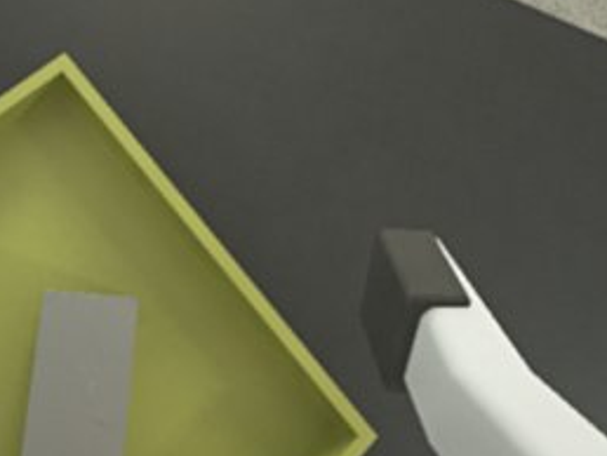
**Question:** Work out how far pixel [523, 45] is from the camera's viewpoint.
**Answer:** I'd estimate 36.5 centimetres.

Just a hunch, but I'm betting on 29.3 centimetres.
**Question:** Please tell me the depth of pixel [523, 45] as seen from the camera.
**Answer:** Depth: 36.5 centimetres.

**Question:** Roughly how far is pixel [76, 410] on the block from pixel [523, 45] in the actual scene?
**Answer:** Roughly 29.2 centimetres in a straight line.

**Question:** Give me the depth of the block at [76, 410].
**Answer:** Estimated at 23.5 centimetres.

